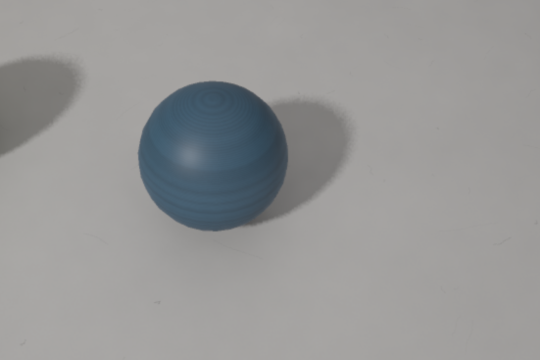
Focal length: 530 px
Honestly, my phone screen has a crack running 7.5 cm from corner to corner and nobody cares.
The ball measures 5.3 cm across.
